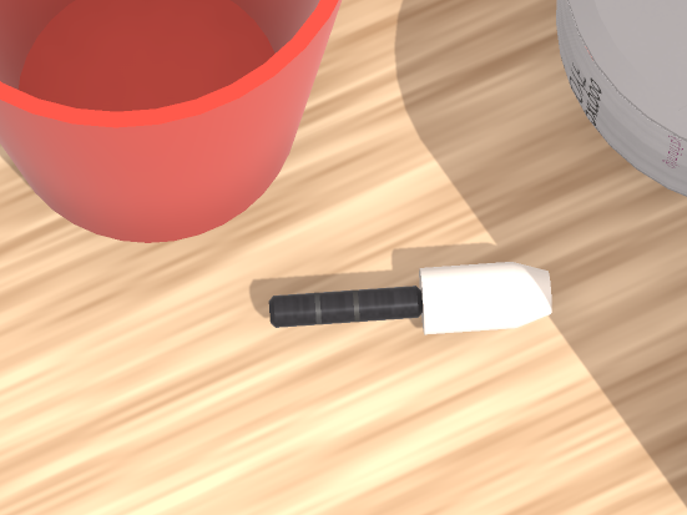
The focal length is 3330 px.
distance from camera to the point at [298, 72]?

About 0.596 m.

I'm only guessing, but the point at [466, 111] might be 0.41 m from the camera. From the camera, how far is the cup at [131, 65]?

About 0.675 m.

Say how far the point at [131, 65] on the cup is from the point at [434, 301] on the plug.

About 0.082 m.

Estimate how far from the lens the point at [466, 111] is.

About 0.675 m.

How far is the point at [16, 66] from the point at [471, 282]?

About 0.103 m.

